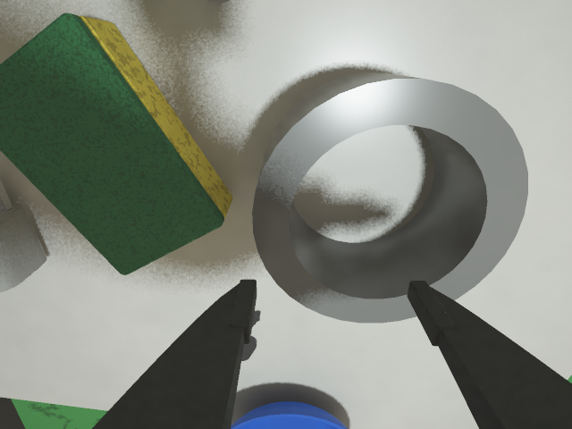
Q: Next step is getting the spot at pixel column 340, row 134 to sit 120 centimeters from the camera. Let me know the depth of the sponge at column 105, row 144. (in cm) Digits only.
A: 13
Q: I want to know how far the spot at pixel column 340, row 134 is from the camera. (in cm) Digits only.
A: 11
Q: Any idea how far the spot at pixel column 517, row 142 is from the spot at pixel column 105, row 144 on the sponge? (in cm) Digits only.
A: 15
